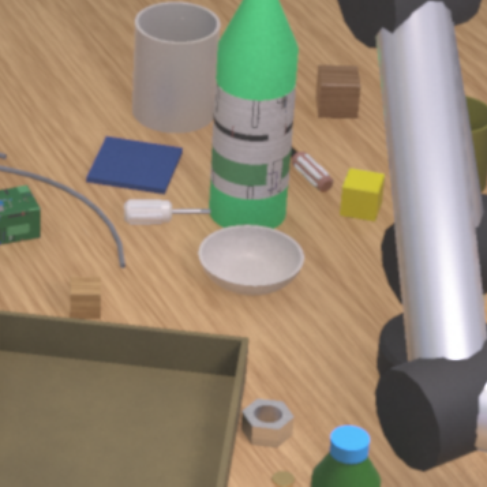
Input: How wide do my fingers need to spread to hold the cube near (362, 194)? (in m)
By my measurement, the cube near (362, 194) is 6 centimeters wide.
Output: 0.06
